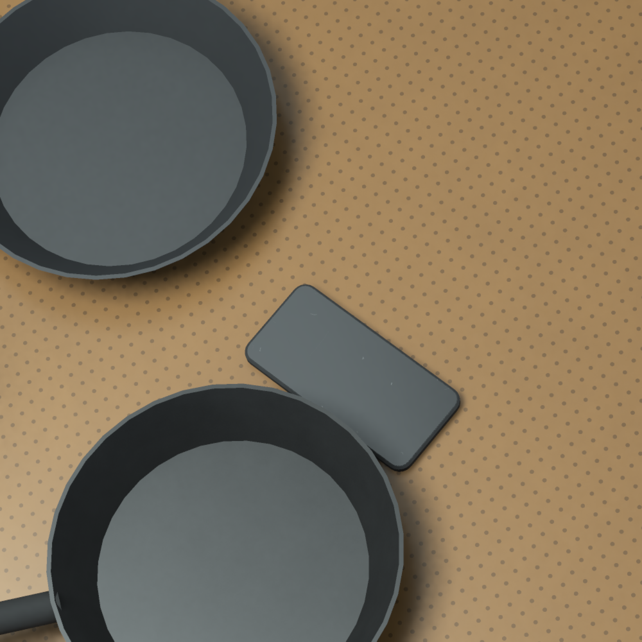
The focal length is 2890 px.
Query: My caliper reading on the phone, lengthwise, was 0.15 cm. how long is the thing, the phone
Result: I think there's been a mix-up: it looks like 0.15m, not 0.15 cm.
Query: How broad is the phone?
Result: about 0.06m
